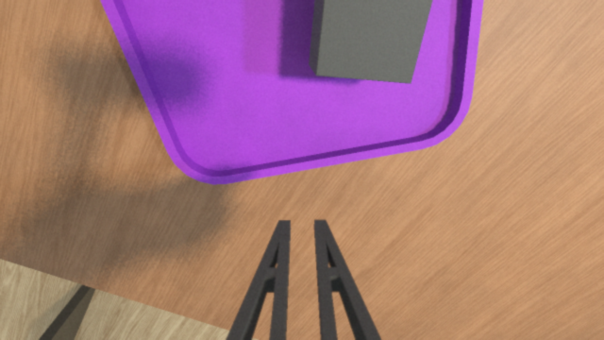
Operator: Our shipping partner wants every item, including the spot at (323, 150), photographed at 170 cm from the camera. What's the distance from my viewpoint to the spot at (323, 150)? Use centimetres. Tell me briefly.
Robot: Maybe 19.1cm.
